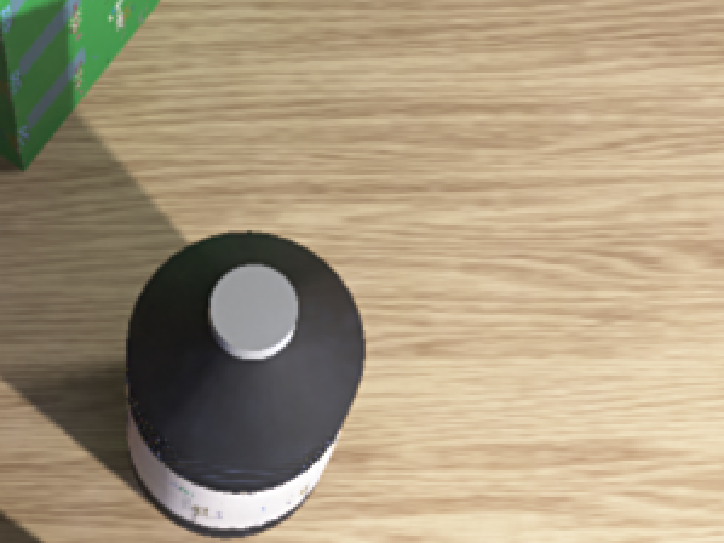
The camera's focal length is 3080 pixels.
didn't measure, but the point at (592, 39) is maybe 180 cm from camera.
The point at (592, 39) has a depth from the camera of 140.4 cm.
